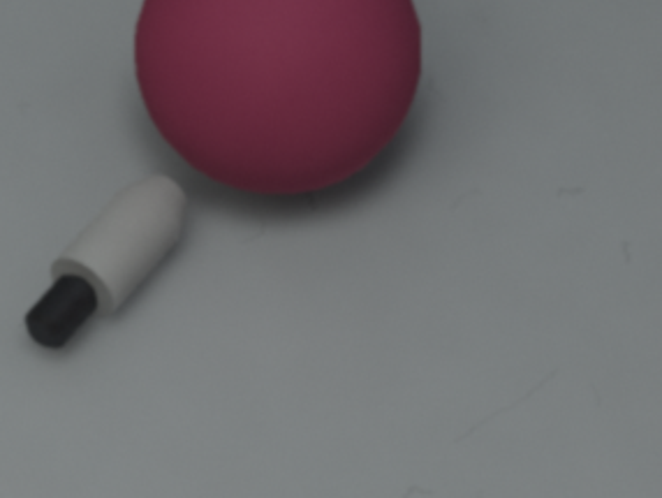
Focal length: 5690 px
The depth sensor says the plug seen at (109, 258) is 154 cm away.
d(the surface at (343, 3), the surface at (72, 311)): 11 cm
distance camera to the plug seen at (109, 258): 154 cm
